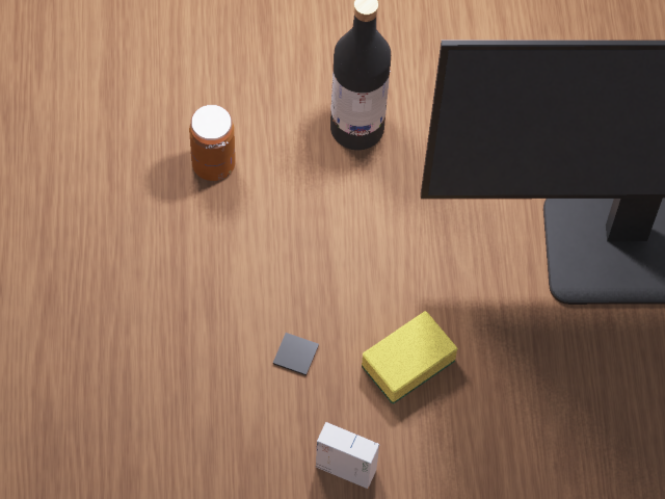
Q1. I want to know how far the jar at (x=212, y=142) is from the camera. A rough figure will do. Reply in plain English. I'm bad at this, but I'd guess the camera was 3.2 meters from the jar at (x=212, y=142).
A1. 2.7 meters from the camera.

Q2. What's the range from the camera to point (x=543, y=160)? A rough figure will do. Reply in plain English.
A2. Depth: 2.5 meters.

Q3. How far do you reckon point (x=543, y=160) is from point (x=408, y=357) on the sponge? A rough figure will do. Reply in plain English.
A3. 0.3 meters

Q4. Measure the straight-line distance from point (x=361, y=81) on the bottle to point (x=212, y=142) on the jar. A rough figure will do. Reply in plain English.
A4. ~0.2 meters

